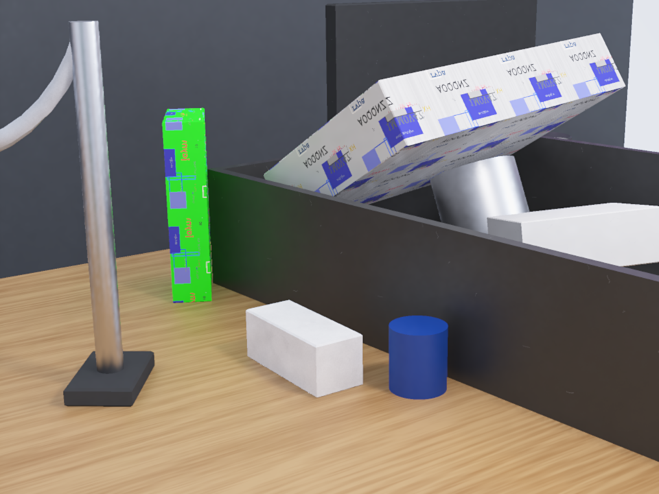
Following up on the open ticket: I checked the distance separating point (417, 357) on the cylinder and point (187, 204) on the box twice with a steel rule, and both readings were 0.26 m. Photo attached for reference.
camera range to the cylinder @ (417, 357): 0.607 m.
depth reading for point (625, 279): 0.528 m.
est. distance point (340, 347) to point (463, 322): 0.079 m.
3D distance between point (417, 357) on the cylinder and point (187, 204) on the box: 0.26 m.
